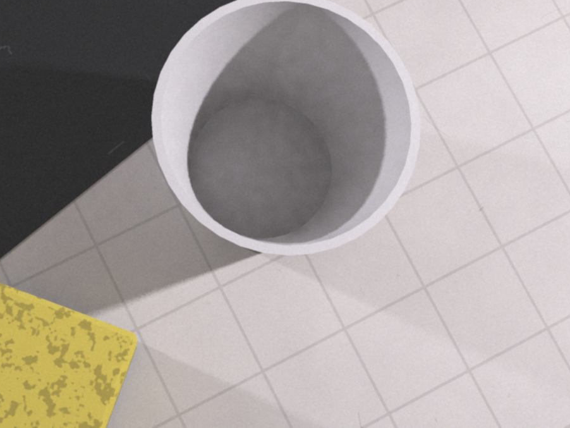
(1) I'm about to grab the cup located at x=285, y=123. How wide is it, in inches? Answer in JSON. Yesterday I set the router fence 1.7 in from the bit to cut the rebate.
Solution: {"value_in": 3.4}
